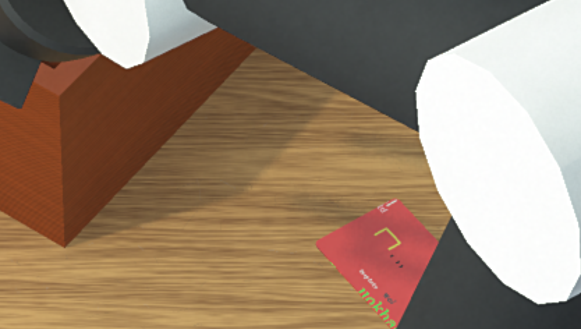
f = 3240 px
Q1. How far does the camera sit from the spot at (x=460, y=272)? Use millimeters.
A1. The depth is 1107 mm.

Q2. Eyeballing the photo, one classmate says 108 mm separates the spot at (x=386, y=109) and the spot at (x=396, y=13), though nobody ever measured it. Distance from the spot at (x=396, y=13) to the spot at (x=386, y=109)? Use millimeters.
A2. About 38 mm apart.

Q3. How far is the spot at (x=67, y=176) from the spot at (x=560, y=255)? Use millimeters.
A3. Approximately 663 mm.

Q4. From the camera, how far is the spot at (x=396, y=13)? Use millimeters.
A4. Around 1085 mm.

